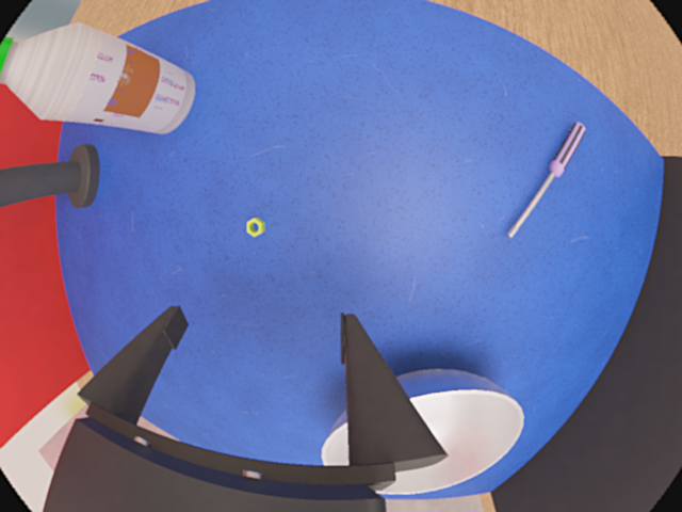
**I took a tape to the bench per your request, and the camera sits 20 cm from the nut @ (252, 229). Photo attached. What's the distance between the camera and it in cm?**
20 cm

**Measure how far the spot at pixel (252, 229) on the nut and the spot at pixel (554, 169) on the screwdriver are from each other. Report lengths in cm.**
26.9 cm

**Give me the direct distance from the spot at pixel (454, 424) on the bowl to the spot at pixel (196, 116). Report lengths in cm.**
42.7 cm

